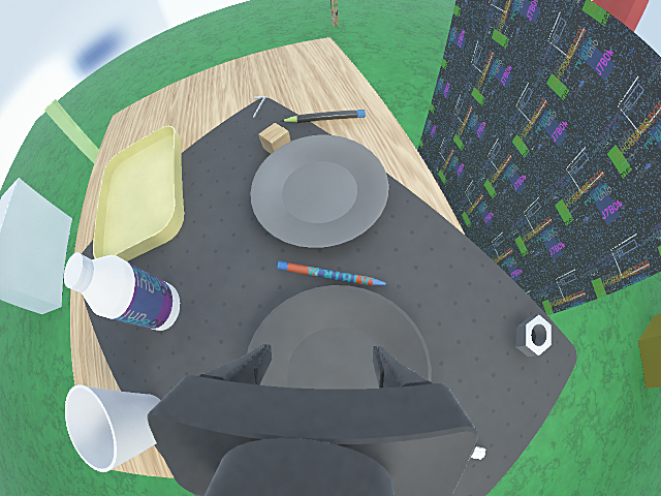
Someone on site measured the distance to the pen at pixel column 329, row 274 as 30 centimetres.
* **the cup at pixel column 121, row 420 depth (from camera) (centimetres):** 16
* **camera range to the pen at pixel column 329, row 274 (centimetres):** 30
